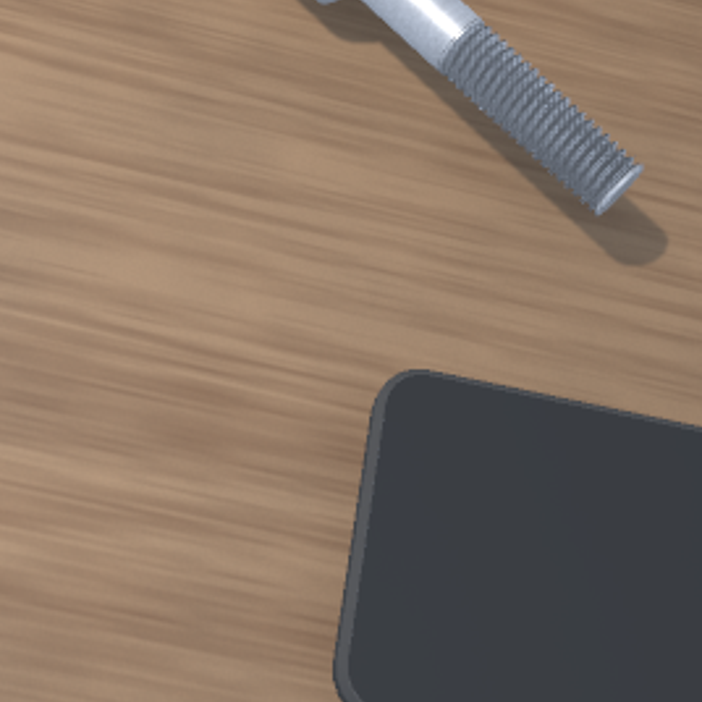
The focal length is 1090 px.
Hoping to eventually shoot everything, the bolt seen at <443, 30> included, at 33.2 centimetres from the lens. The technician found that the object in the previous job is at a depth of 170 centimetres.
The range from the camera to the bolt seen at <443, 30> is 25.9 centimetres.
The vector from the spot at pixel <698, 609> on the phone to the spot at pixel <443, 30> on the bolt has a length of 14.2 centimetres.
